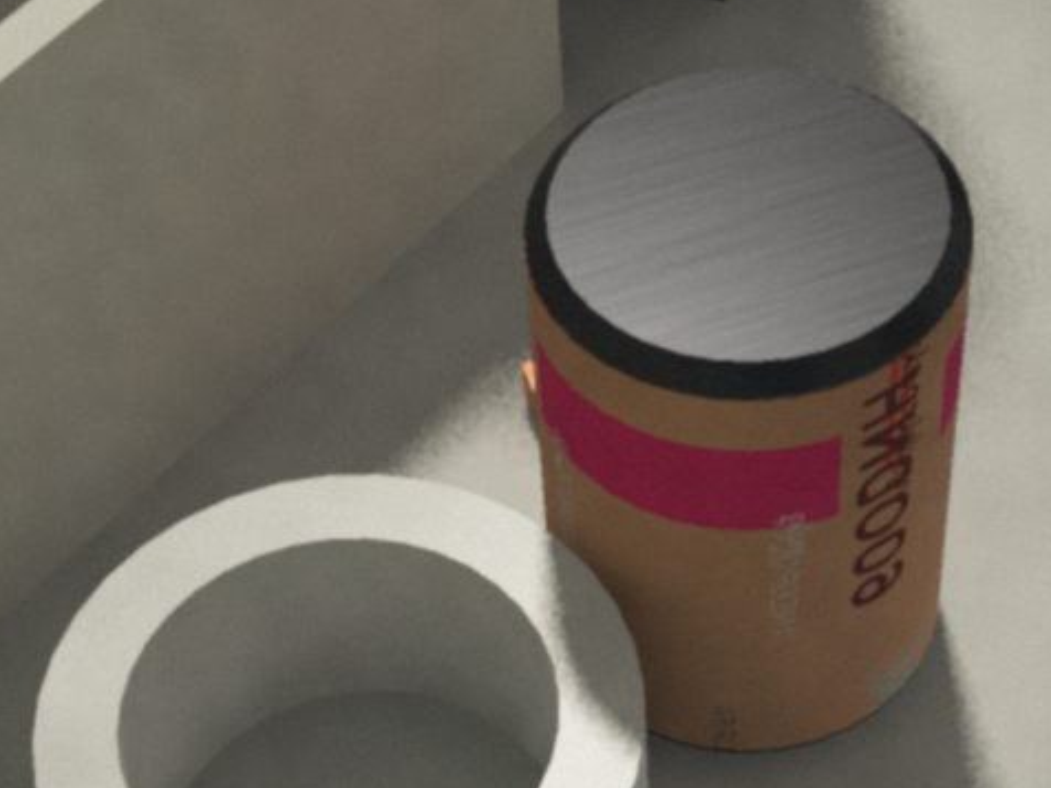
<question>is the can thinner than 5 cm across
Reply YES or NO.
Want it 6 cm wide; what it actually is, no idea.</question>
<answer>NO</answer>
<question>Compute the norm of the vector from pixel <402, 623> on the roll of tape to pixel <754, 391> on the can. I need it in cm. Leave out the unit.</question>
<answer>11</answer>
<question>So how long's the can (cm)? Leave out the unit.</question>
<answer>13</answer>
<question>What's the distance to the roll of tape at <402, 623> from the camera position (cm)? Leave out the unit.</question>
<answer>55</answer>
